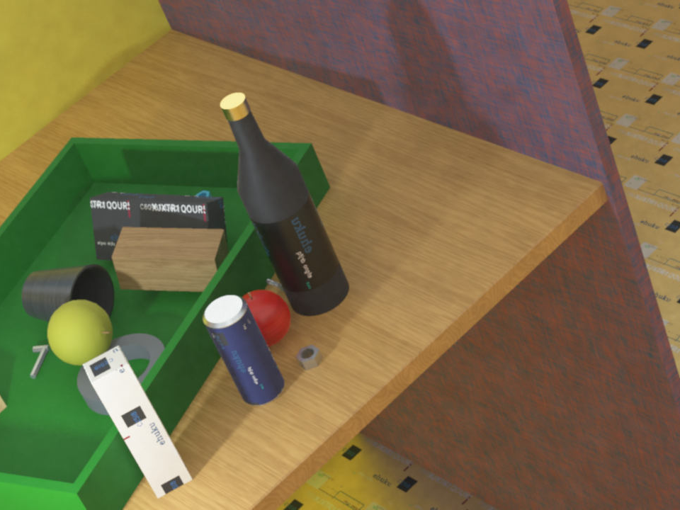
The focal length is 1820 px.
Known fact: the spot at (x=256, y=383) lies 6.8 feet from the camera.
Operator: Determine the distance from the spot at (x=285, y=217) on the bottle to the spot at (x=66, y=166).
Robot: about 1.8 feet
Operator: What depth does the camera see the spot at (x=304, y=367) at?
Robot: about 7 feet
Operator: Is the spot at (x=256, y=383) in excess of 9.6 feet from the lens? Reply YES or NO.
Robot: NO
